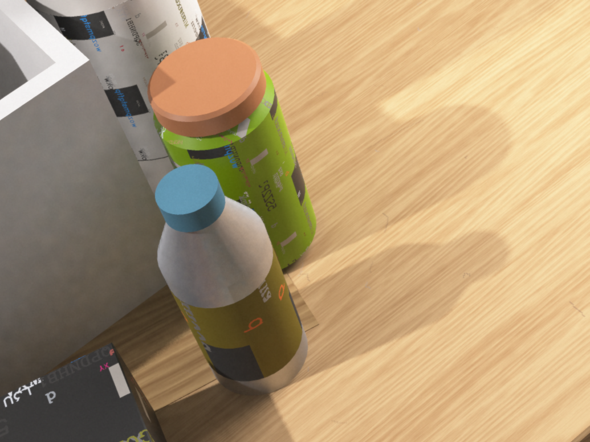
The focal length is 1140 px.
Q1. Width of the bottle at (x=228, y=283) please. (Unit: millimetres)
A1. 53 mm.

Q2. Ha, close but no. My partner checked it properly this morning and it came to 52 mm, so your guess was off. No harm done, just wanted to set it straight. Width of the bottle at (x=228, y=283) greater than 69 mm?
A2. No.

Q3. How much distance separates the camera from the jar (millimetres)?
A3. 557 mm.

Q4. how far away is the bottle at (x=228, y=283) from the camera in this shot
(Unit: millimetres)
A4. 524 mm.

